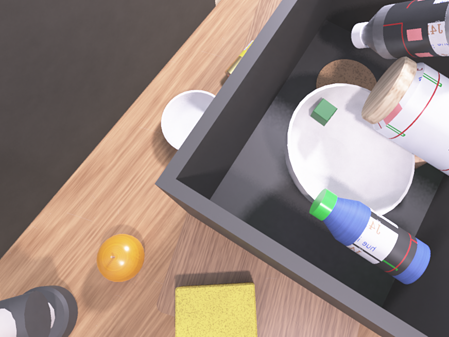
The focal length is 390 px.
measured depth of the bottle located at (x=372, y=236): 0.374 metres
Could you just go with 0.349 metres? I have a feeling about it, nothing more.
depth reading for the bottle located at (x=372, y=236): 0.374 metres
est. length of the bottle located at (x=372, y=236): 0.121 metres
